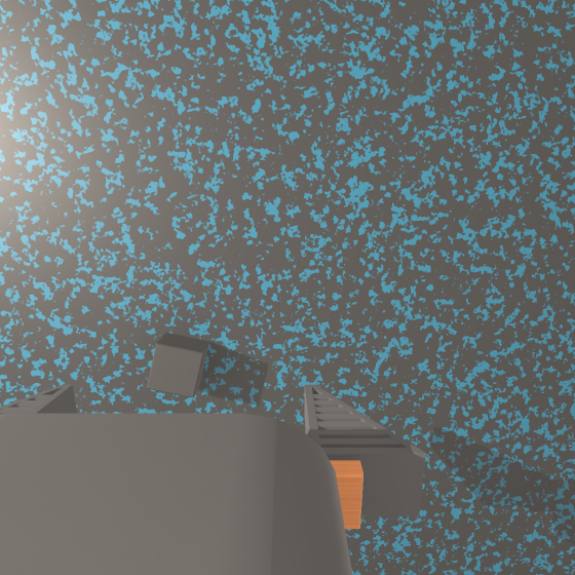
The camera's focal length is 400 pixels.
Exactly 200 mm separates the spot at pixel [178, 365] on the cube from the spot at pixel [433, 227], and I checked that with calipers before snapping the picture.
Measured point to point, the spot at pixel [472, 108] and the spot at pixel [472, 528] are 320 mm apart.
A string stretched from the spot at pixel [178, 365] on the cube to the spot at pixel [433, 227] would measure 200 mm.
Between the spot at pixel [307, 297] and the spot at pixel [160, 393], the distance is 126 mm.
